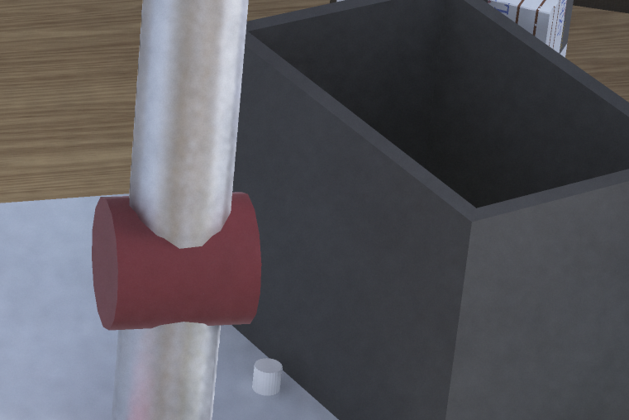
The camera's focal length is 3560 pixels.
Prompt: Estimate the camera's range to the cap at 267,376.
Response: Approximately 2.49 meters.

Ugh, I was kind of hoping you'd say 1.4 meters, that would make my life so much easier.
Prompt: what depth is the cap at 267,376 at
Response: Approximately 2.49 meters.

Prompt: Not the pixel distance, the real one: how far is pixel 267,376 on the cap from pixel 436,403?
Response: Approximately 0.17 meters.

